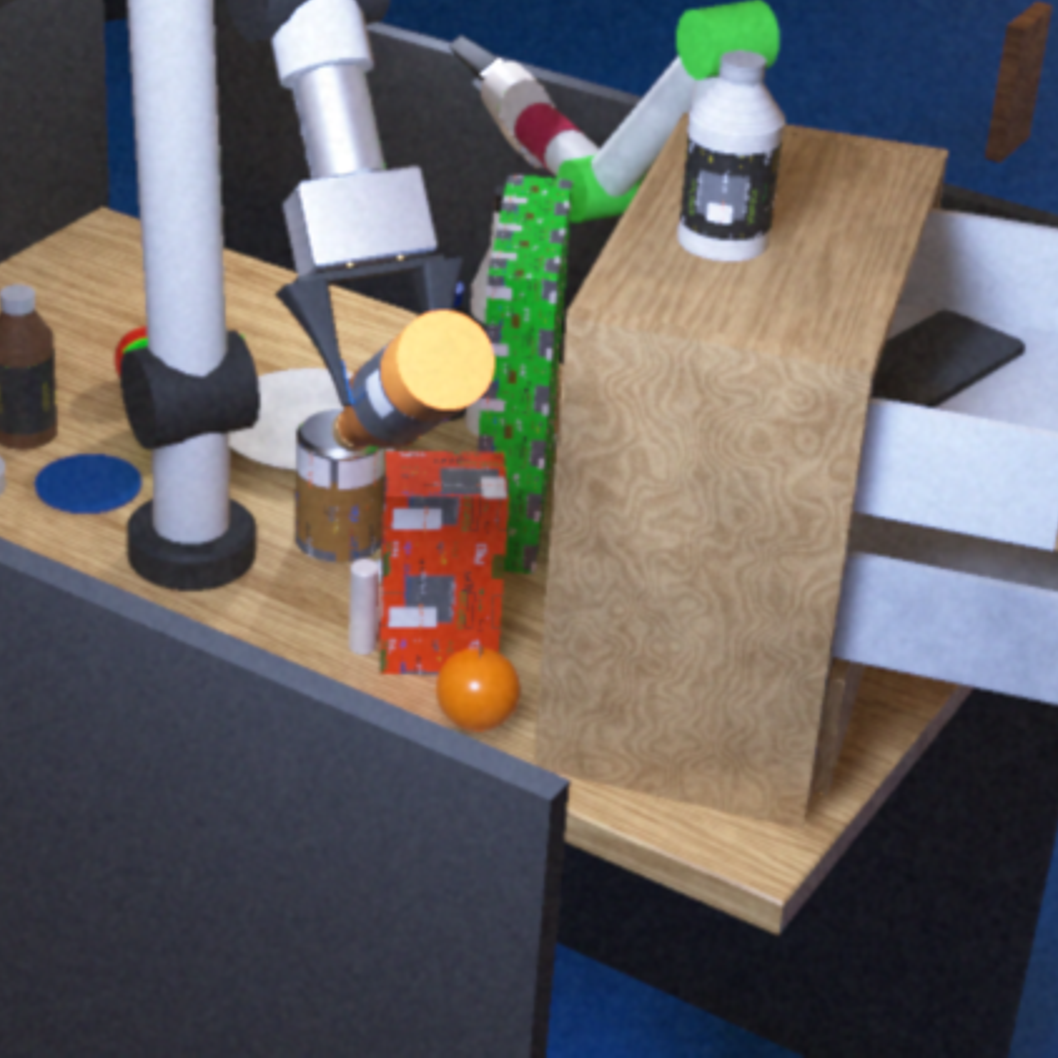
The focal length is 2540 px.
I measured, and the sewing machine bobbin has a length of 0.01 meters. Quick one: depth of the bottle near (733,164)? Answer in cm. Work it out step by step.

True size: about 14.4 cm
Endpoints: (721, 259), (744, 50)
Size in pixels = sqrt((744 - 721)^2 + (259 - 50)^2) = 210 px
Depth = focal length * true size / size in pixels = 2540 * 14.4 / 210 = 174.2 cm
